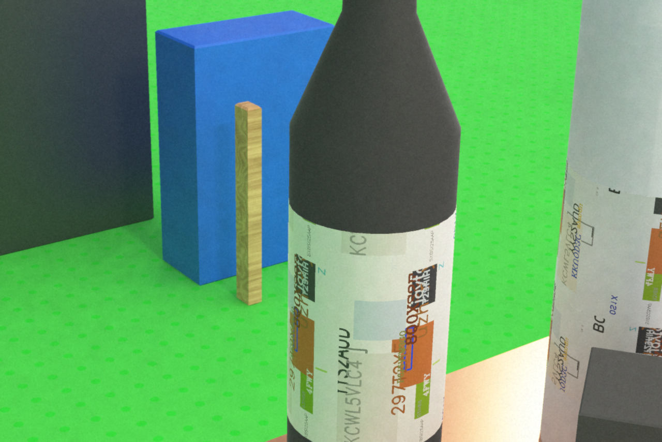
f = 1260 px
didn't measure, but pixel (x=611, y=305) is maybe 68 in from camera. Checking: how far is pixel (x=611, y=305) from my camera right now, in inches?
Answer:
About 23.6 in.
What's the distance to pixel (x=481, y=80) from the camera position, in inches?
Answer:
153.4 in or so.
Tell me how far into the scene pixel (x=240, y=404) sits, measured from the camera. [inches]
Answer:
It's roughly 83 in from the lens.
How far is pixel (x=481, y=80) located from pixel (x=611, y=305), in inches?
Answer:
That's roughly 131.8 in.
